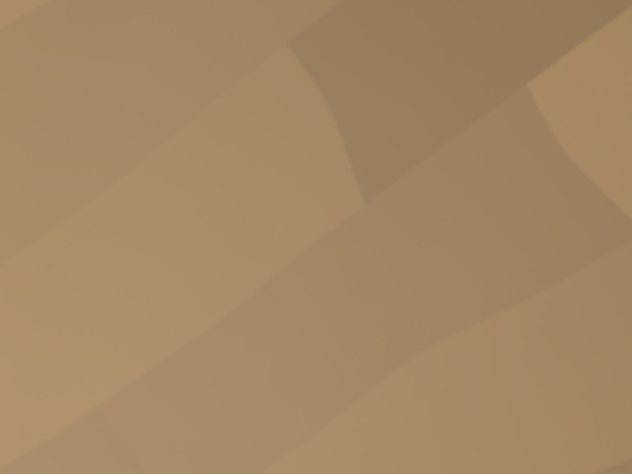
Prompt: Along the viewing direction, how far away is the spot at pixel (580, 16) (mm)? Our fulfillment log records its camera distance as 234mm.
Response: 234mm

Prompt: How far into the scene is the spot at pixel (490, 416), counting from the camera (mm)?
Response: 253mm

